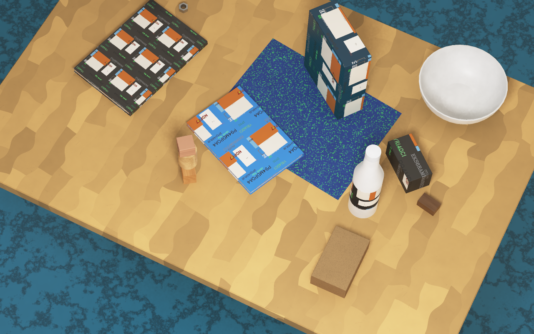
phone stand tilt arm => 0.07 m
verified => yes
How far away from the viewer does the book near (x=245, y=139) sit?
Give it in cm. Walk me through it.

Actual span: about 14.7 cm
Endpoints: (220, 161), (269, 116)
Span in the image = sqrt((269 - 220)^2 + (161 - 116)^2) = 67 px
Focal length: about 1370 px
Depth = focal length * actual span / span in the image = 1370 * 14.7 / 67 = 300.6 cm
